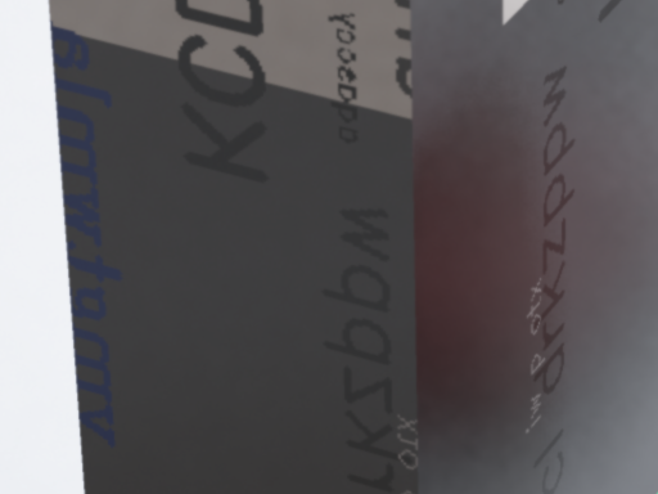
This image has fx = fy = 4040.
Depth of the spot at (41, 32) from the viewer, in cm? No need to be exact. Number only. 65
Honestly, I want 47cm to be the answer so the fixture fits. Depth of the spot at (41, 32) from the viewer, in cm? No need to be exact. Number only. 65
